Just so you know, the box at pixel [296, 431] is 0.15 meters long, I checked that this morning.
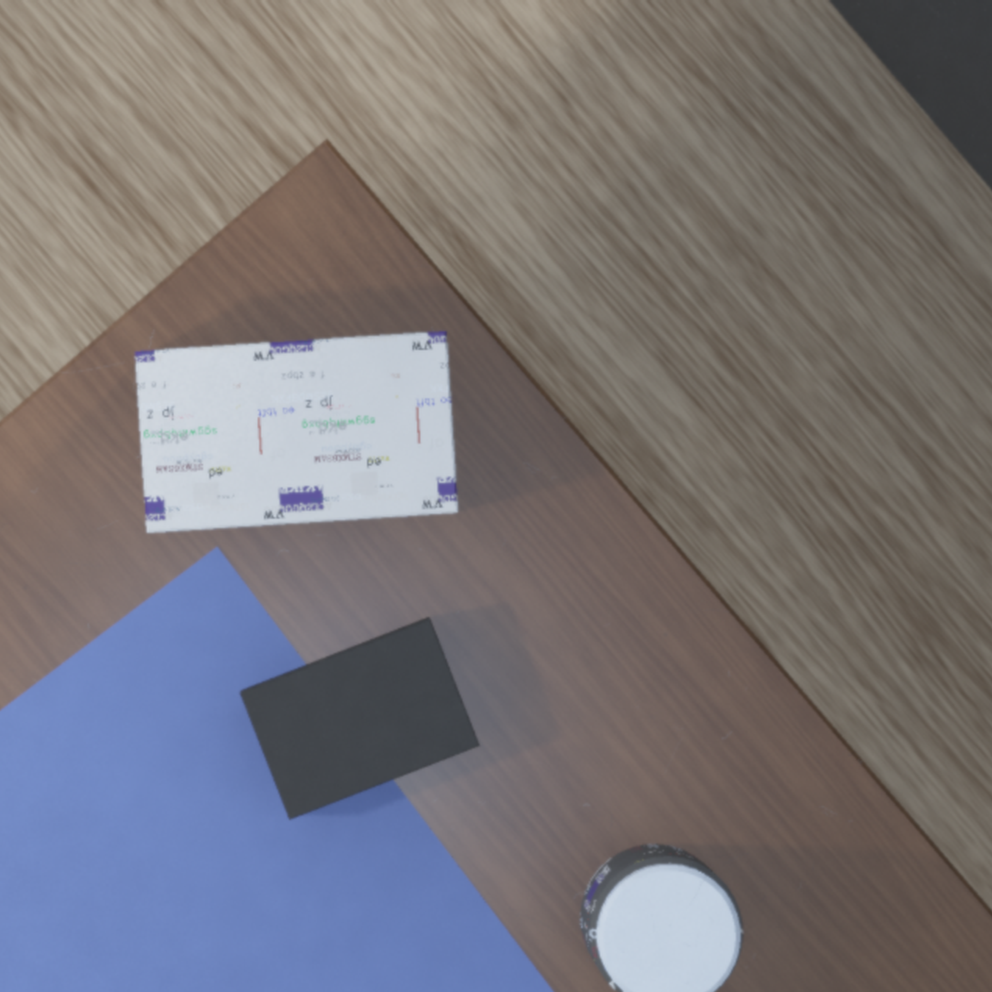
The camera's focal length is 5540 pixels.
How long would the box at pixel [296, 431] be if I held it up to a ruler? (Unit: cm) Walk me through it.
Real size = 15.0 cm (your figure)
There's nothing to calculate: the length is 15.0 cm.
